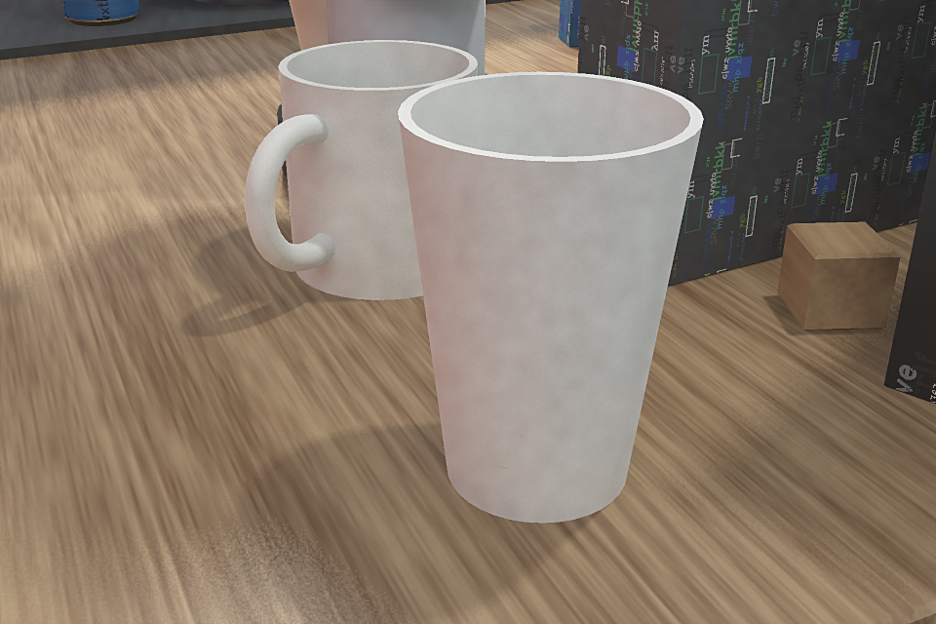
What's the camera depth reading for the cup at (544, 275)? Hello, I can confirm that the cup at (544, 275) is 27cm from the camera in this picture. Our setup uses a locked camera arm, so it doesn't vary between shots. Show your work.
Distance from the camera = 27.0 cm (as stated)
There's nothing to calculate: the depth is 27.0 cm.
